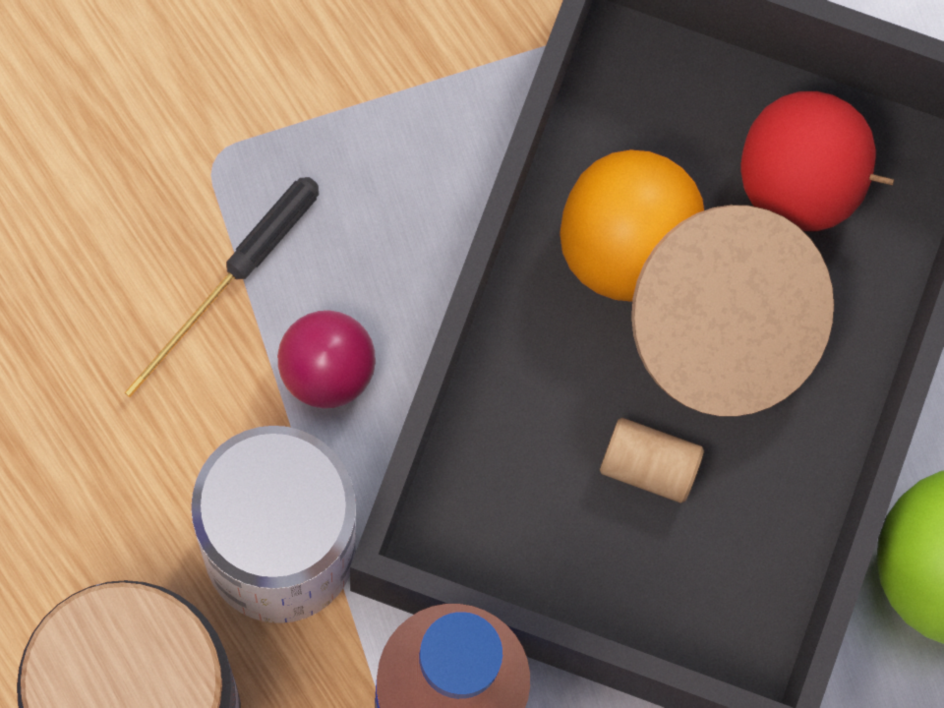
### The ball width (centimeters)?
around 4.2 cm

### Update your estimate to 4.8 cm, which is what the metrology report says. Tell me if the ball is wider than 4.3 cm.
yep

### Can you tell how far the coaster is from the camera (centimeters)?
around 160.1 cm

